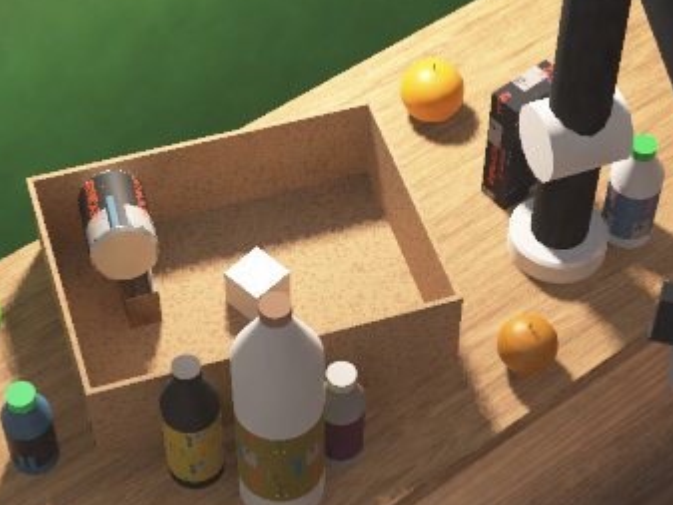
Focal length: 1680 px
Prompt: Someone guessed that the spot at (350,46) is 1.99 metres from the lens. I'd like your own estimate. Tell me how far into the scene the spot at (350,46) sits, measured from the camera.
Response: ~2.42 metres

